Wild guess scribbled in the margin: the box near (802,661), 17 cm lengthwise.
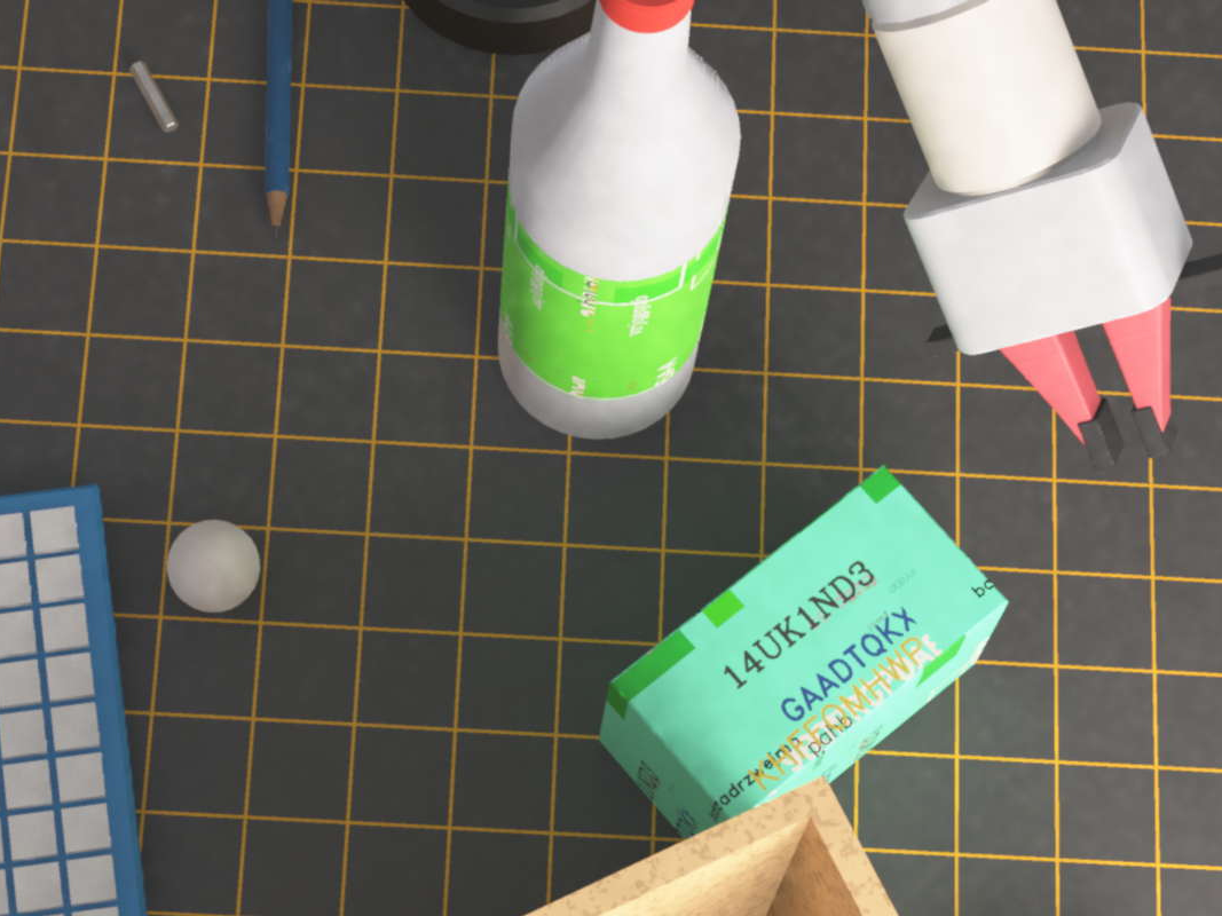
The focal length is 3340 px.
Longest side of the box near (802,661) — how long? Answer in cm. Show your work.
Distance ≈ 119.4 cm
Edges: (645, 791), (954, 544)
Span in the image = sqrt((954 - 645)^2 + (791 - 544)^2) = 396 px
Actual span = distance * span in the image / focal length = 119.4 * 396 / 3340 = 14.2 cm
